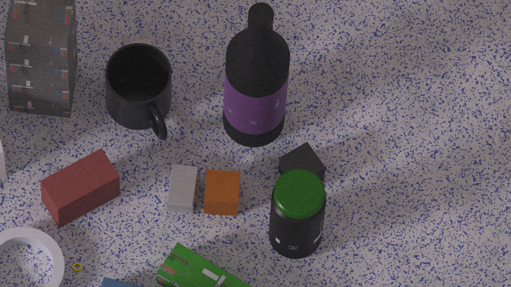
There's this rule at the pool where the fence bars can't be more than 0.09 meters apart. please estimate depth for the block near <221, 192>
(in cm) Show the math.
Actual size ≈ 4.1 cm
Edge pixels: (204, 191), (238, 193)
Apparent size = √((238 - 204)² + (193 - 191)²) = 34 px
Focal length ≈ 3650 px
Depth = focal length × actual size / apparent size = 3650 × 4.1 / 34 = 440.1 cm
